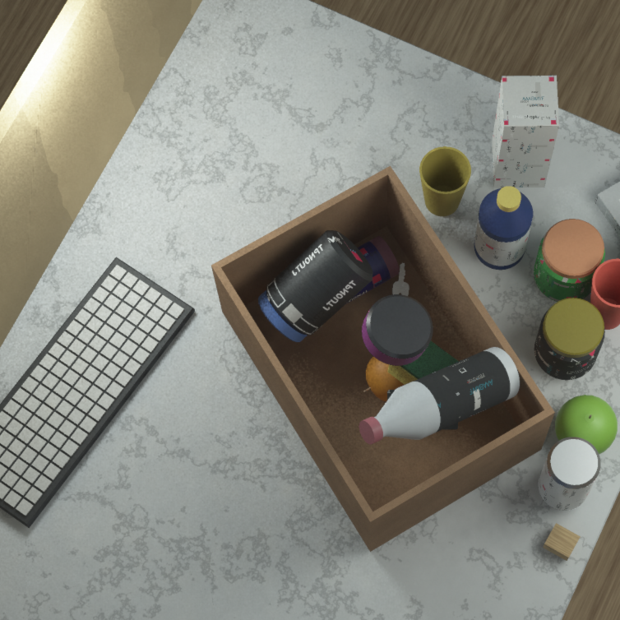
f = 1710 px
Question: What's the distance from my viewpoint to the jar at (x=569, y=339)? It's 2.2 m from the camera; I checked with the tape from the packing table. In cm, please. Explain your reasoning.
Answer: Depth = 220.0 cm (from the question)
There's nothing to calculate: the depth is 220.0 cm.
